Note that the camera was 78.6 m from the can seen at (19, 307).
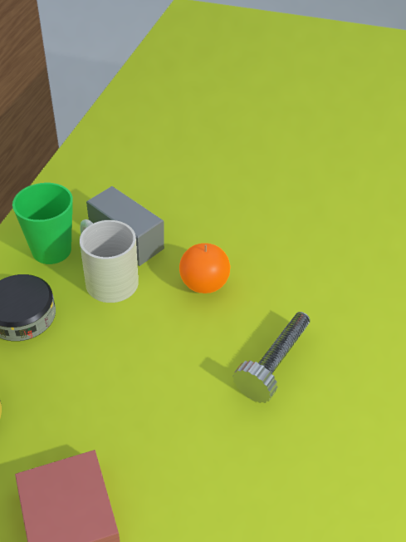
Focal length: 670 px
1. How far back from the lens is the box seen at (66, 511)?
62.4 cm
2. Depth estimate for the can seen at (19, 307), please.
About 78.6 cm, going by the photo. Is 78.6 m a typo?
